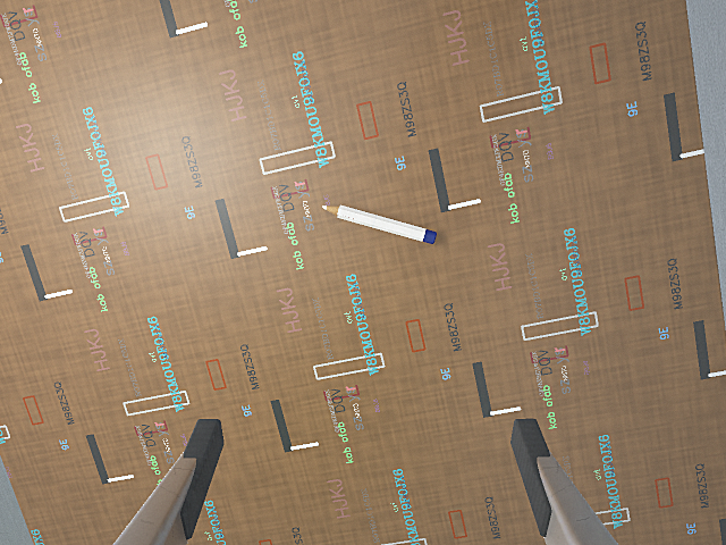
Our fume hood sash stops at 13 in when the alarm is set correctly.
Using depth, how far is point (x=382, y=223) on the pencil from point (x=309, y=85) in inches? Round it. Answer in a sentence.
The straight-line distance between point (x=382, y=223) on the pencil and point (x=309, y=85) is 5 in.
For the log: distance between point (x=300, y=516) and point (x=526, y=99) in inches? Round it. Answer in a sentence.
Measured point to point, point (x=300, y=516) and point (x=526, y=99) are 15 in apart.
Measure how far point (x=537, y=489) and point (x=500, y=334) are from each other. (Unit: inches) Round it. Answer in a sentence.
The straight-line distance between point (x=537, y=489) and point (x=500, y=334) is 13 in.
